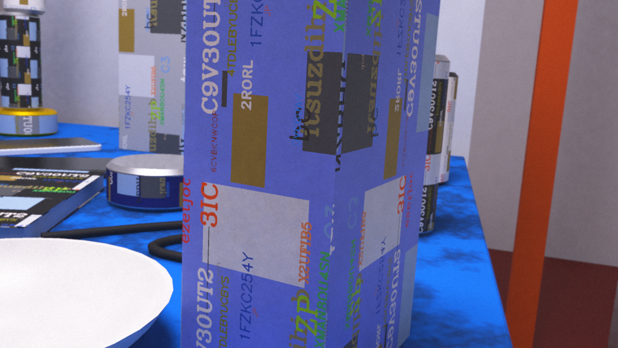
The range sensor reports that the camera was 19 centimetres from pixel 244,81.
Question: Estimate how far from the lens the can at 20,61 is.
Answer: 80.8 centimetres.

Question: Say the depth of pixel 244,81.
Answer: 19 centimetres.

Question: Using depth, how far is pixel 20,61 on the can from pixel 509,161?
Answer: 235 centimetres.

